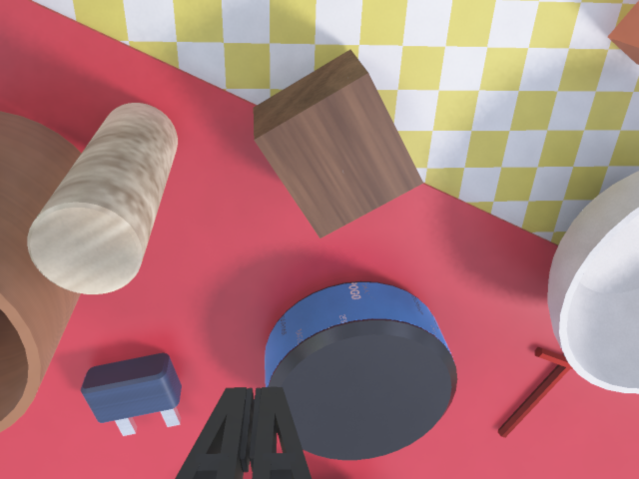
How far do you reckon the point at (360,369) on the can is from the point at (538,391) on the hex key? roughly 12.4 centimetres
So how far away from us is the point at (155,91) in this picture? It's about 19.1 centimetres away.
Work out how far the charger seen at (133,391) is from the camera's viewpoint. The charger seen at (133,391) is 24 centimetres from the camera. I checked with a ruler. Based on your figure, 24 centimetres.
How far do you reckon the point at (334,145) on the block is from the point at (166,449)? 20.1 centimetres
